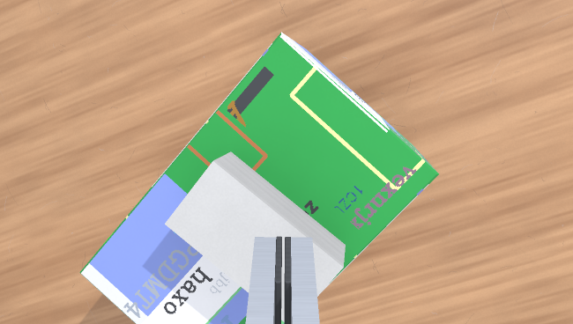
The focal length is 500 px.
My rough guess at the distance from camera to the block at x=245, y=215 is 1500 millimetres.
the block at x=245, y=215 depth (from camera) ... 168 millimetres.
